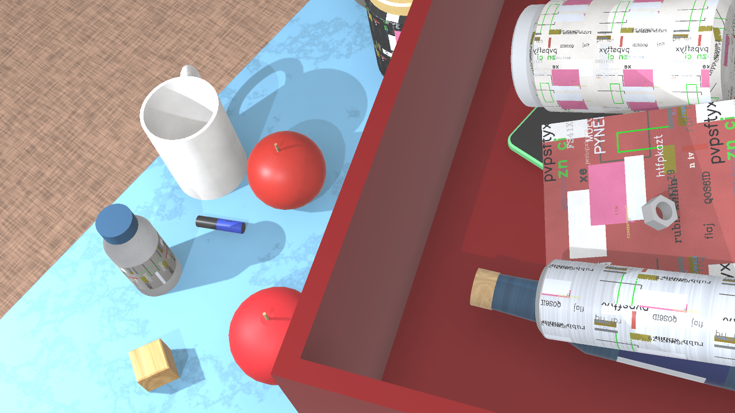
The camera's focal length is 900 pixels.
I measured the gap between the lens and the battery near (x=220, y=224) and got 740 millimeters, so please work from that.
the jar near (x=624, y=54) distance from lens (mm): 582
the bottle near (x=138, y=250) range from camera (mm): 667
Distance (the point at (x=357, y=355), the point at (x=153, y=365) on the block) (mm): 179
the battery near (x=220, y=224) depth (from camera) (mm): 740
